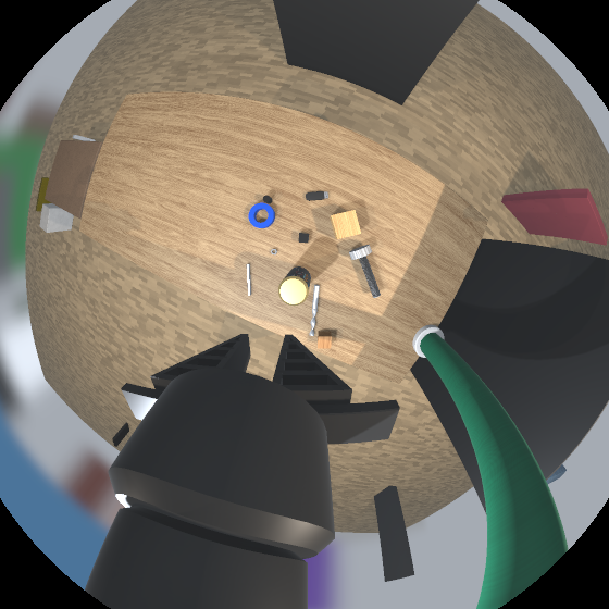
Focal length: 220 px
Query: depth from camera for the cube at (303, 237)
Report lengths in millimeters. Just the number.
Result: 464
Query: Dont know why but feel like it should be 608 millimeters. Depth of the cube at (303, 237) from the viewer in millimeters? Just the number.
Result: 464
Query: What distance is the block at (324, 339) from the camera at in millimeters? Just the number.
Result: 518
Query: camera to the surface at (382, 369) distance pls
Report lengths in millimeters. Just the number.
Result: 570
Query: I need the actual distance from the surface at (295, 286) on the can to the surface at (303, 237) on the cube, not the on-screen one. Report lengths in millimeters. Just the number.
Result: 140
